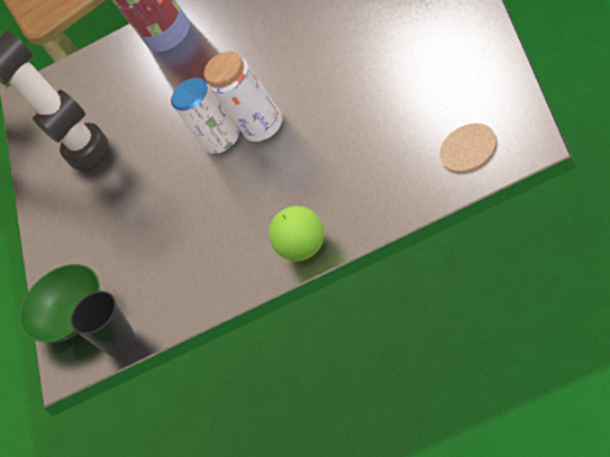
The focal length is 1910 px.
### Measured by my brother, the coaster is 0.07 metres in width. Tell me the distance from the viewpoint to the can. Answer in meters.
2.45

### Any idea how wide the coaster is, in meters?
0.07

